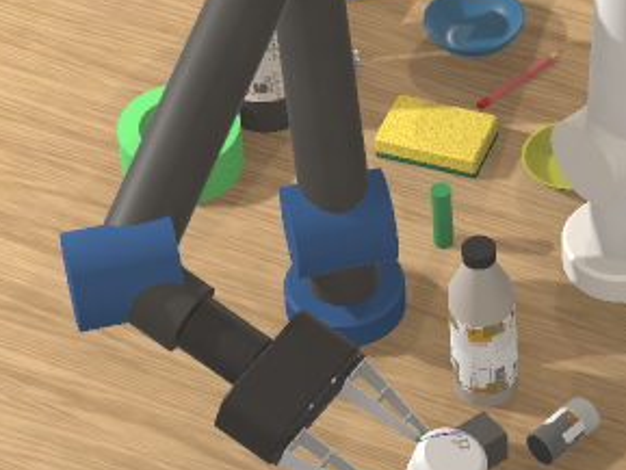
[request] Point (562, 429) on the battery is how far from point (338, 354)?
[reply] 0.31 metres
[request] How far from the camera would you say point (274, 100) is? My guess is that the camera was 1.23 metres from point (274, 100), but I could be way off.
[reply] 4.14 metres
